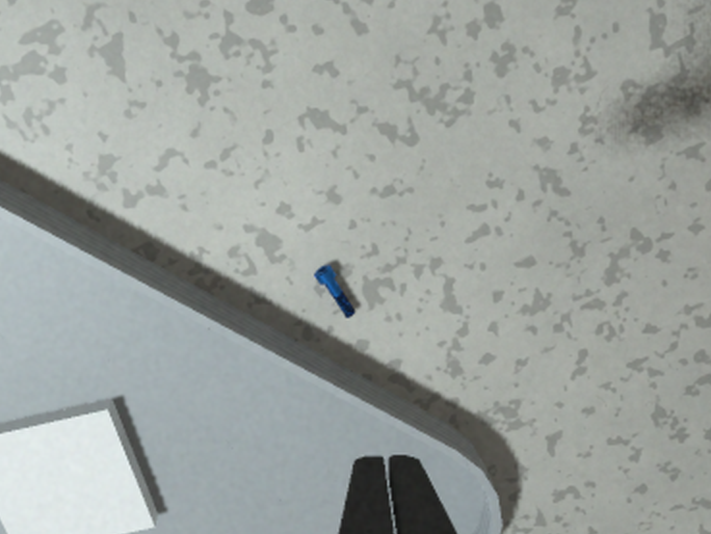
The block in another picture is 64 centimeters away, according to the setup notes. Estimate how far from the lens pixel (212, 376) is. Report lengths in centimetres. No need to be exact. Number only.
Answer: 24
